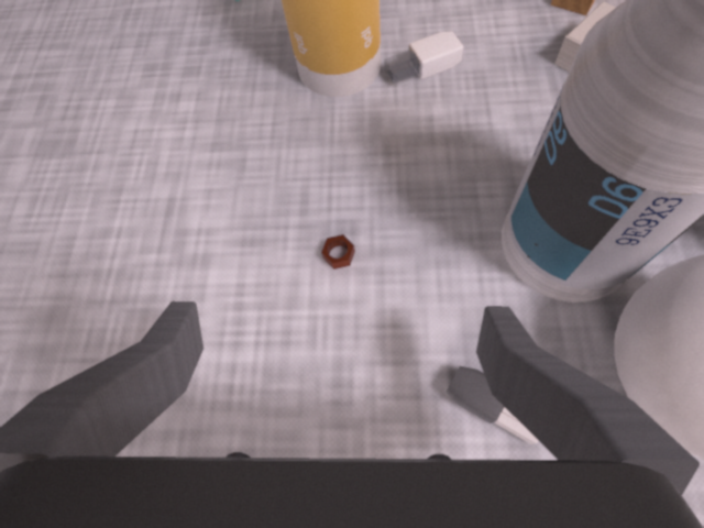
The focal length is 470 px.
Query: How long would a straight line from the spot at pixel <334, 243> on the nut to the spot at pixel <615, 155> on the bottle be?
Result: Straight line: 0.118 m.
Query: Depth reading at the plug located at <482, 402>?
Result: Roughly 0.167 m from the viewpoint.
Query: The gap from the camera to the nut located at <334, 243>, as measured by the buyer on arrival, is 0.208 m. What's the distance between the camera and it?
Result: 0.208 m.
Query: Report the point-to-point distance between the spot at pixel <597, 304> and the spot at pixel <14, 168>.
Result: Straight line: 0.291 m.
